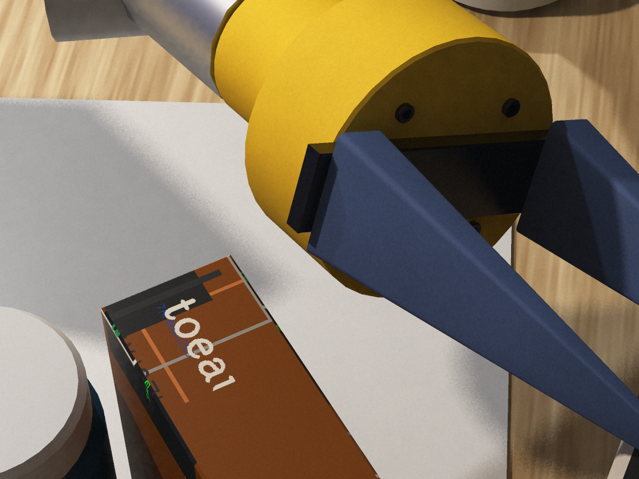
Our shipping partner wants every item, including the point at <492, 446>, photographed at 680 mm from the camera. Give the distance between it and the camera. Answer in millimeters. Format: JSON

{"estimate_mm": 685}

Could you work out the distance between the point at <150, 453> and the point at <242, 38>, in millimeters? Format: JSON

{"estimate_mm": 110}

